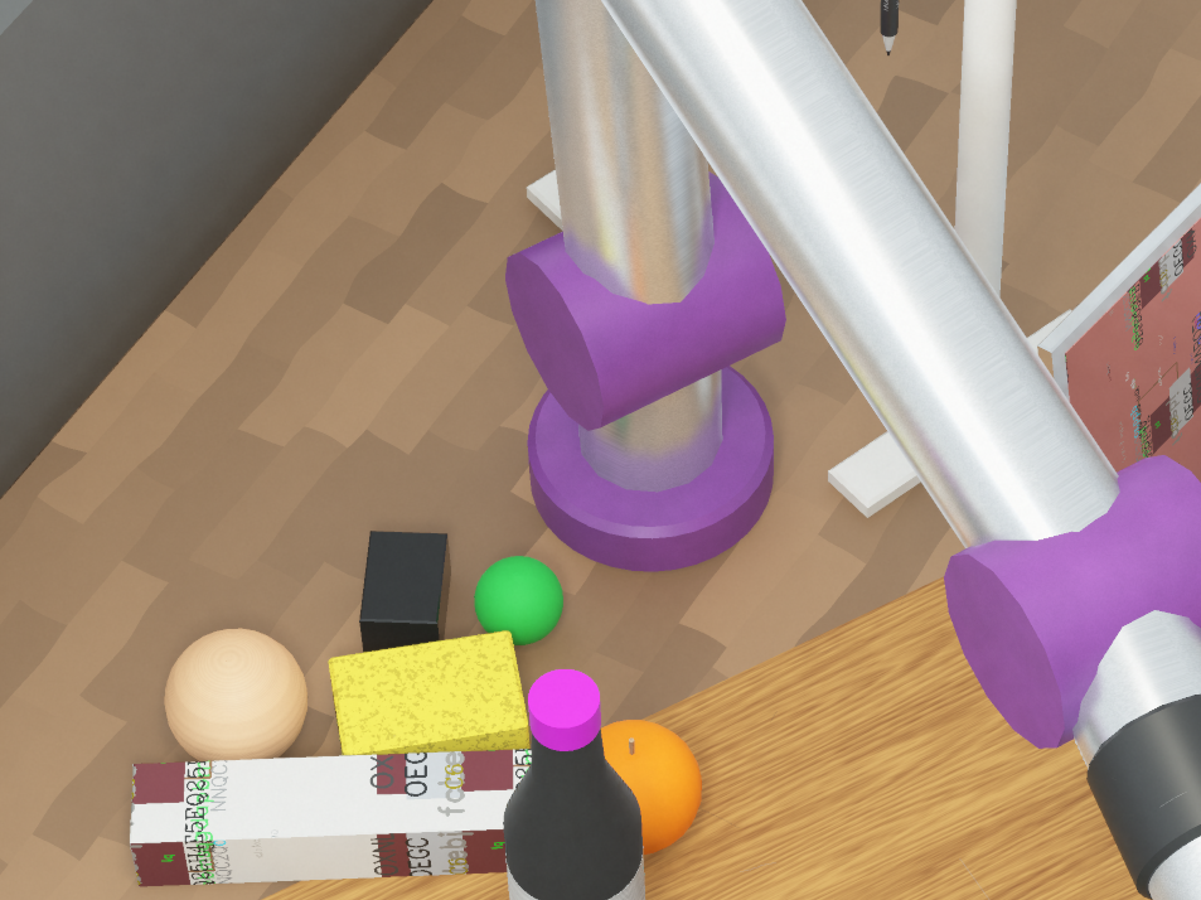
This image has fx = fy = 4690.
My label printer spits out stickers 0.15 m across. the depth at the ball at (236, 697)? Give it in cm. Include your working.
Actual size ≈ 6.5 cm
Edge pixels: (165, 697), (306, 691)
Size in the image = √((306 - 165)² + (697 - 691)²) = 141 px
Distance = focal length · actual size / size in the image = 4690 · 6.5 / 141 = 216.2 cm
